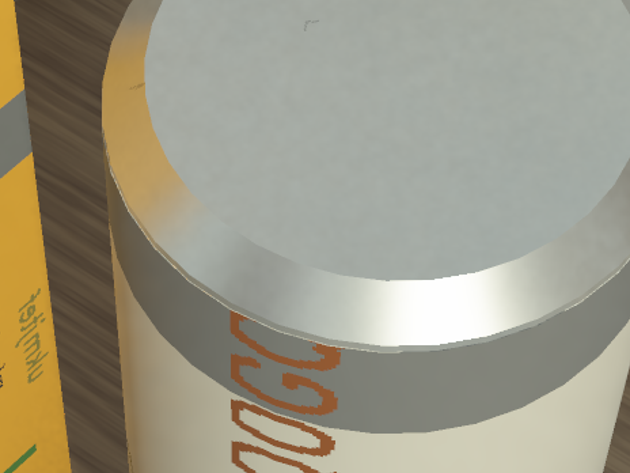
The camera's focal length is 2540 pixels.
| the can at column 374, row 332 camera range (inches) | 8.6 |
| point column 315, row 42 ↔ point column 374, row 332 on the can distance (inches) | 1.2 |
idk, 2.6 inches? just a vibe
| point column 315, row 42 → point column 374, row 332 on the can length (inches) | 1.2 |
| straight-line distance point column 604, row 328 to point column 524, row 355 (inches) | 0.4 |
